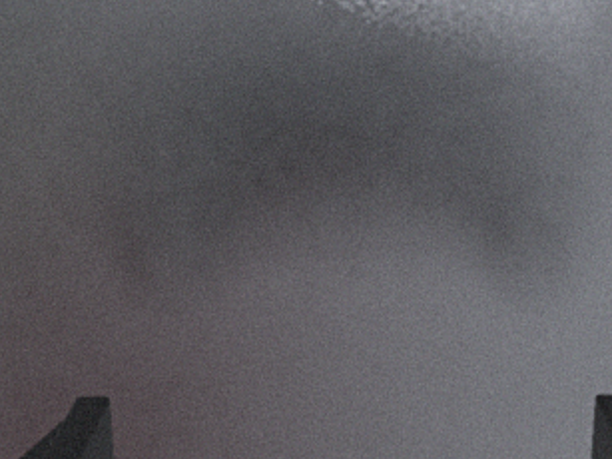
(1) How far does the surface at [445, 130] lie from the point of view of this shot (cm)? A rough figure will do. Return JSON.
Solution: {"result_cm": 20}
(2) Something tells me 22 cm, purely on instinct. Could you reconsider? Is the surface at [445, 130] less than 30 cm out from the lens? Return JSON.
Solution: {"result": true}
